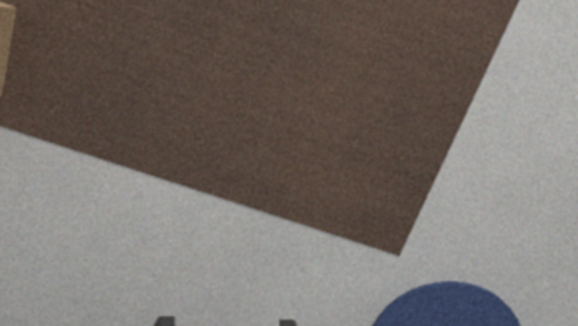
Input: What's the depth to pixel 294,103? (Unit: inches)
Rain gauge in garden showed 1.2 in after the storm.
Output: 10.9
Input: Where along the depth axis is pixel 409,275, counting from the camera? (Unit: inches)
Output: 12.3
